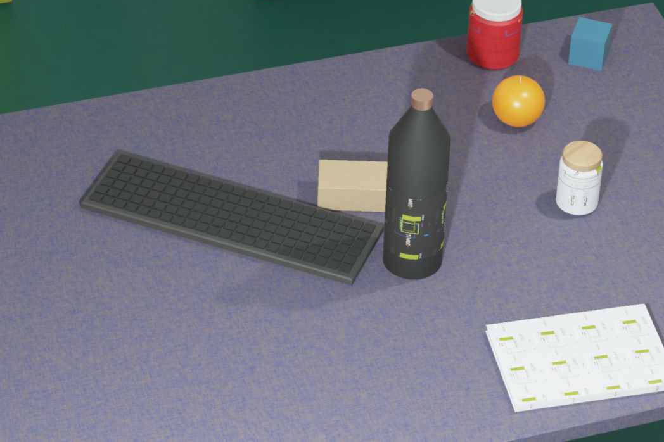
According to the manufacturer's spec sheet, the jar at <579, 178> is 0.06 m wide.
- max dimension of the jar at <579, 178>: 0.11 m
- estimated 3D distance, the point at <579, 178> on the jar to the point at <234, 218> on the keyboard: 0.5 m
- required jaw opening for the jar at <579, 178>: 0.06 m
